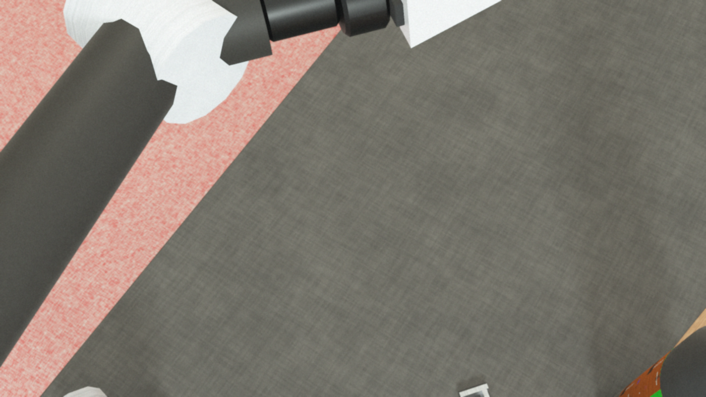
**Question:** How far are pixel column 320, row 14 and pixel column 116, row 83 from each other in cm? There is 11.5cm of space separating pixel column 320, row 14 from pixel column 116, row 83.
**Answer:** 11.5cm

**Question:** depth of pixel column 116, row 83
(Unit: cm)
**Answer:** 37cm

